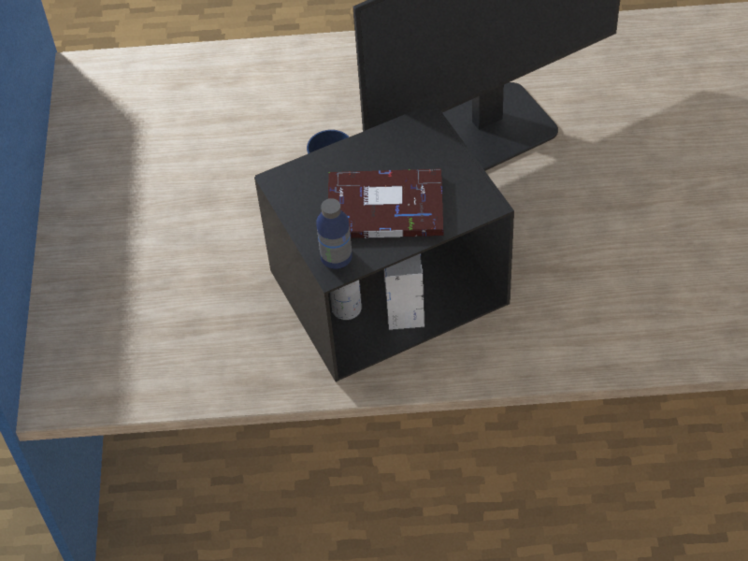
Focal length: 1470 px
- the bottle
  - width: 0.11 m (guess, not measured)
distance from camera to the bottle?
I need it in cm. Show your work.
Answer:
Real size ≈ 4.8 cm
Edges: (318, 235), (349, 231)
Apparent size = sqrt((349 - 318)^2 + (235 - 231)^2) = 31 px
Distance = focal length * real size / apparent size = 1470 * 4.8 / 31 = 227.6 cm
